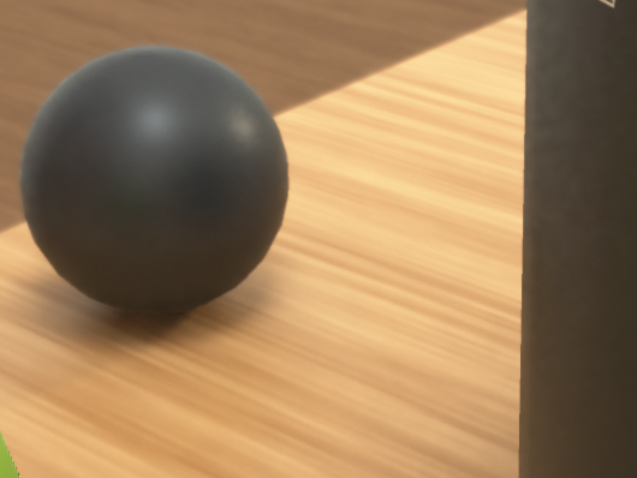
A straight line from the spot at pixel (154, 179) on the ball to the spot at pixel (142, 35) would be 279.9 centimetres long.
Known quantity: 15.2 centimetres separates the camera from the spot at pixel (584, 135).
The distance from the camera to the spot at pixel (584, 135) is 15.2 centimetres.
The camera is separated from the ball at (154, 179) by 24.3 centimetres.
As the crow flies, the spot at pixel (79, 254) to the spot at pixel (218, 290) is 2.1 centimetres.
